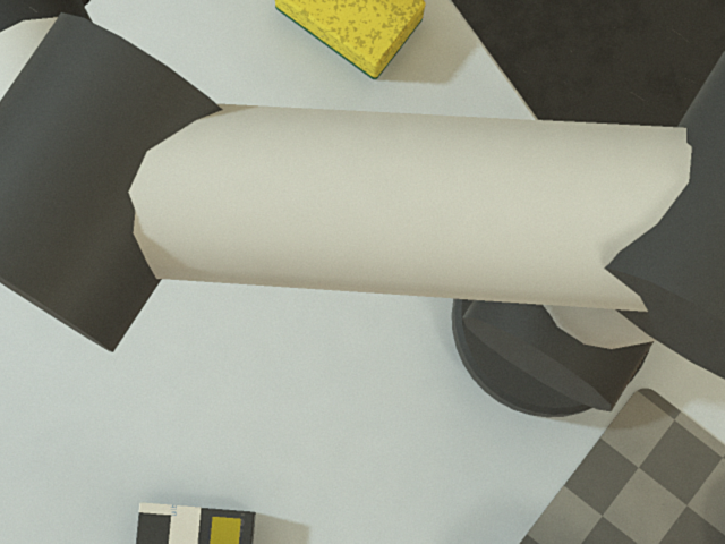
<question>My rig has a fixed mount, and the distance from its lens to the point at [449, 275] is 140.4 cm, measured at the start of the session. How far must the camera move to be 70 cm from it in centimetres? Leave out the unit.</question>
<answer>70.4</answer>
